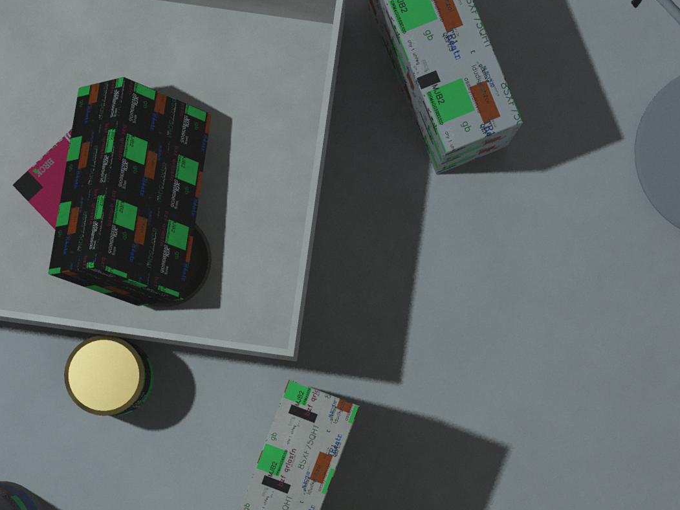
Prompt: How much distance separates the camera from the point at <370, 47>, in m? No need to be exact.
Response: 2.3 meters, roughly.

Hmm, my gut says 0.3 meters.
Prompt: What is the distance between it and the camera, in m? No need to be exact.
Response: Estimated at 2.3 meters.

